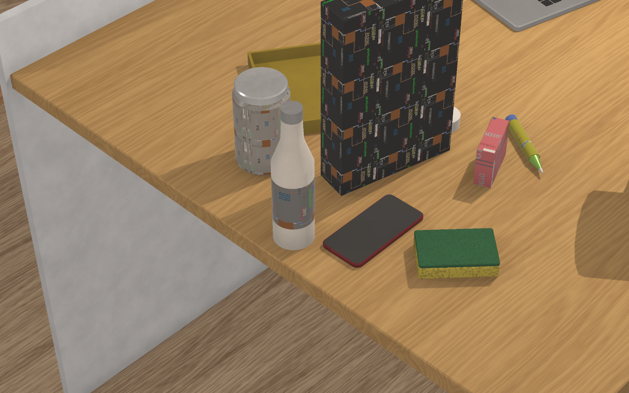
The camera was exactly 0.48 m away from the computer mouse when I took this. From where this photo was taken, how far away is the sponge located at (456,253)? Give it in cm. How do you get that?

True size ≈ 11.4 cm
Endpoints: (414, 254), (497, 252)
Size in the image = √((497 − 414)² + (254 − 252)²) = 83 px
Focal length ≈ 1270 px
Distance from the camera = focal length × true size ÷ size in the image = 1270 × 11.4 ÷ 83 = 174.4 cm
